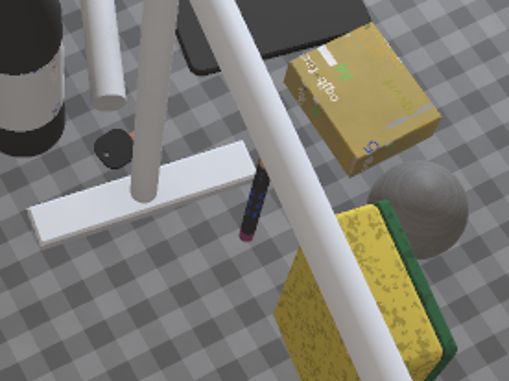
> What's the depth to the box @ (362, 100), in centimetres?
91.5 centimeters
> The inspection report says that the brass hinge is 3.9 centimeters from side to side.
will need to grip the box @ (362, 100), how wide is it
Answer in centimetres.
7.6 centimeters
